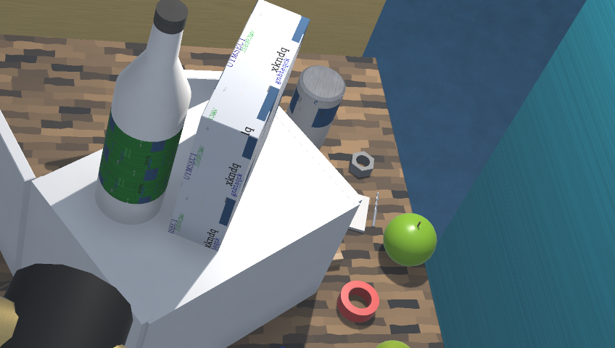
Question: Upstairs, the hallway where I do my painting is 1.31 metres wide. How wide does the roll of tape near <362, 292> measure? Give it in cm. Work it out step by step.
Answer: Distance from the camera ≈ 154.4 cm
Endpoints: (341, 292), (375, 311)
Size in pixels = sqrt((375 - 341)^2 + (311 - 292)^2) = 39 px
Focal length ≈ 1180 px
Real size = distance from the camera * size in pixels / focal length = 154.4 * 39 / 1180 = 5.1 cm
